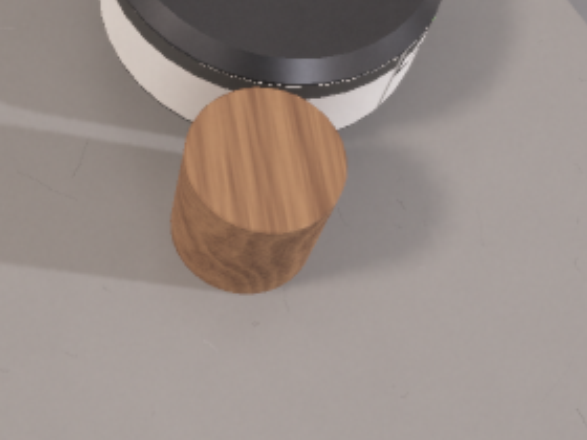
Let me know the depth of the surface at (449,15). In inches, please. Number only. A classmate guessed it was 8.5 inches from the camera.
11.7
